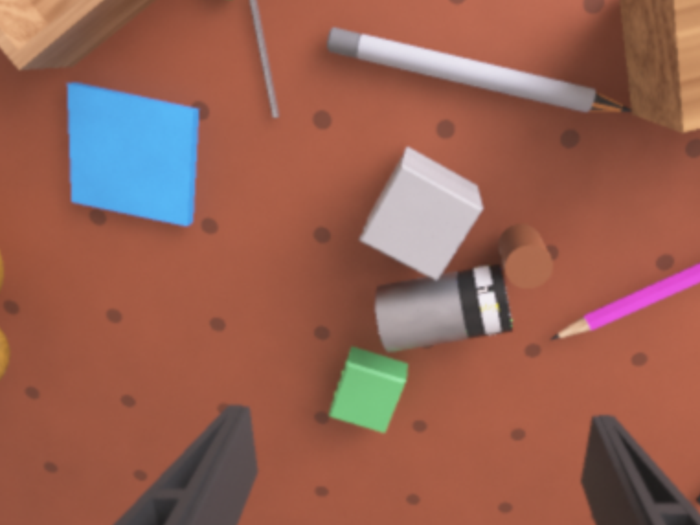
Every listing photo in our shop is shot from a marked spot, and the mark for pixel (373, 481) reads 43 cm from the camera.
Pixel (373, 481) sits 43 cm from the camera.
